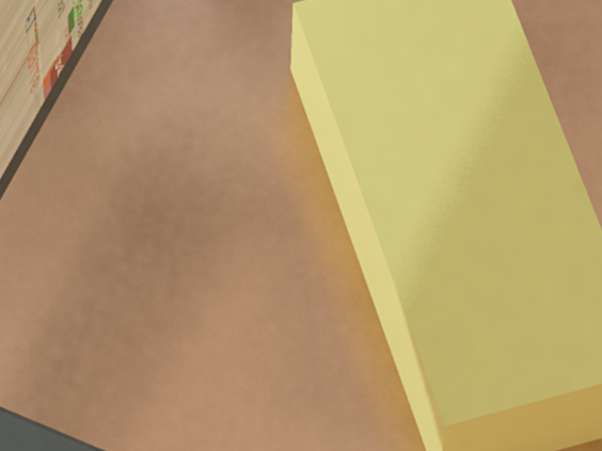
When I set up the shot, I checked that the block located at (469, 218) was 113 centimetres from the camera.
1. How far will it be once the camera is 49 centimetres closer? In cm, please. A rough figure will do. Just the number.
64
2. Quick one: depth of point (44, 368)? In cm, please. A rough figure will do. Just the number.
115
